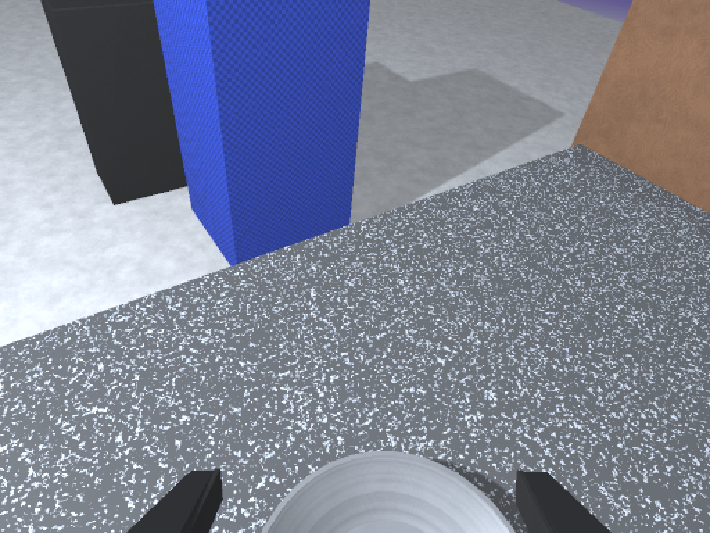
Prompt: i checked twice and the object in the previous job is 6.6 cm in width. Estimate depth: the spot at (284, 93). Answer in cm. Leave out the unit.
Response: 123.3

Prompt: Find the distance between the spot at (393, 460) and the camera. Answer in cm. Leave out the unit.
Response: 29.2

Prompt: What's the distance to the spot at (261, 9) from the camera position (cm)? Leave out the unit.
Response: 107.1

